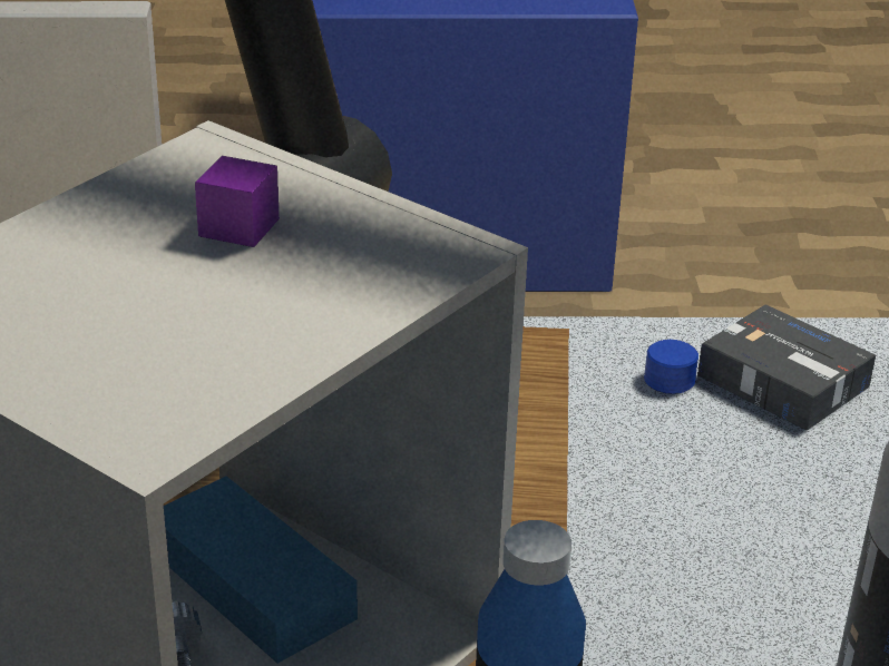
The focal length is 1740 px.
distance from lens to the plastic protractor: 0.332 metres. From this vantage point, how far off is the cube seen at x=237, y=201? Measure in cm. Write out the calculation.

Real size ≈ 4.0 cm
Edge pixels: (195, 193), (277, 208)
Apparent size = √((277 − 195)² + (208 − 193)²) = 83 px
Depth = focal length × real size ÷ apparent size = 1740 × 4.0 ÷ 83 = 83.9 cm
